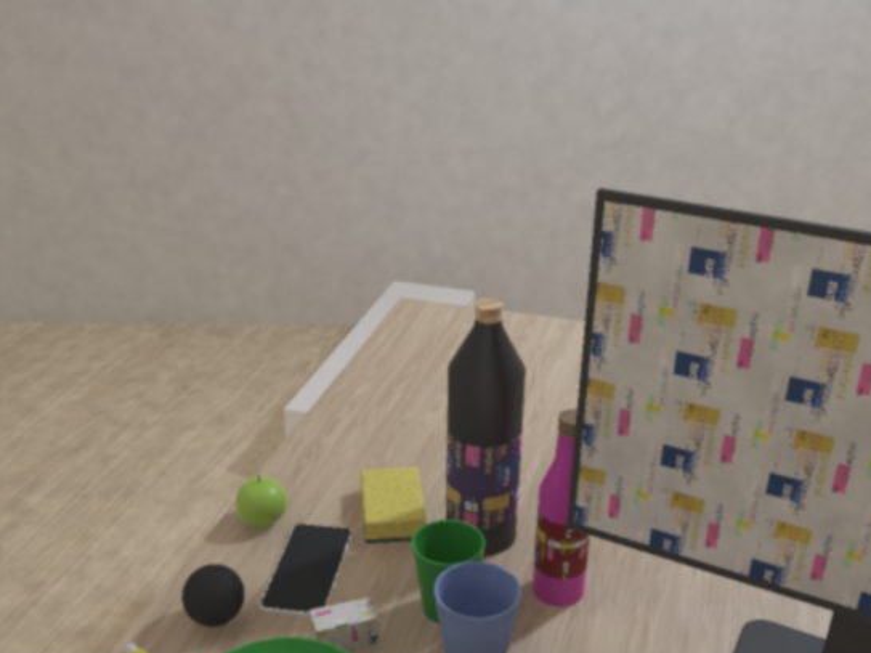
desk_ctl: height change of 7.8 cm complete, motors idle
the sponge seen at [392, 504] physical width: 7.3 cm.
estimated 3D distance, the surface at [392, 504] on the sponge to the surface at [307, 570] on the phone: 13.7 cm.
